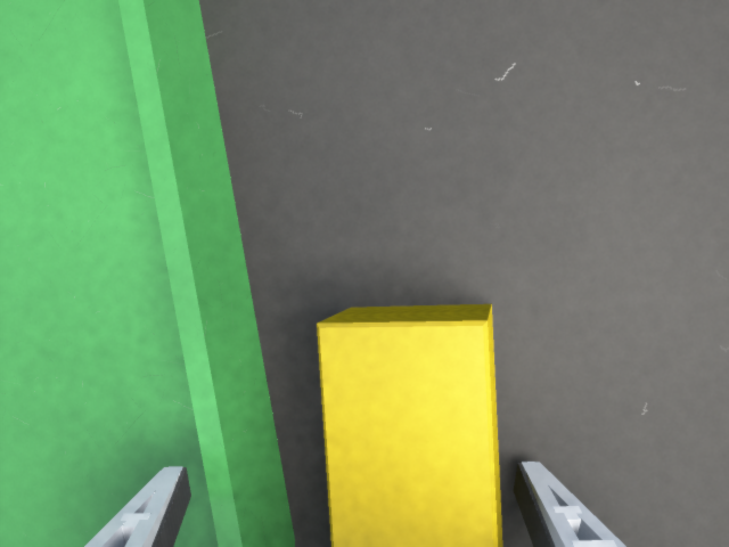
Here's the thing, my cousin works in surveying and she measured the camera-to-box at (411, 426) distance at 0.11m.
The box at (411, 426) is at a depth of 0.11m.
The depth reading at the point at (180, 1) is 0.14m.
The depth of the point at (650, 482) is 0.12m.
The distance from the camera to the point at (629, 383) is 0.12m.
